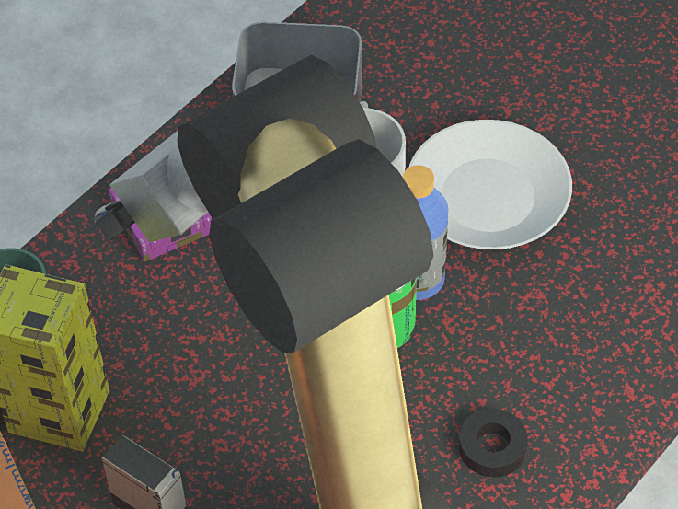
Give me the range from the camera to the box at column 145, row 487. I'd say 1.58 metres.
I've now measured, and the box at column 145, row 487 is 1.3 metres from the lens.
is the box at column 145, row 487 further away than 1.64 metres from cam Nope.
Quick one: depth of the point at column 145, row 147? Depth: 1.58 metres.
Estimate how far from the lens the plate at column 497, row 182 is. The depth is 1.55 metres.
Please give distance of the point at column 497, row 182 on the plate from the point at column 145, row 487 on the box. 0.44 metres
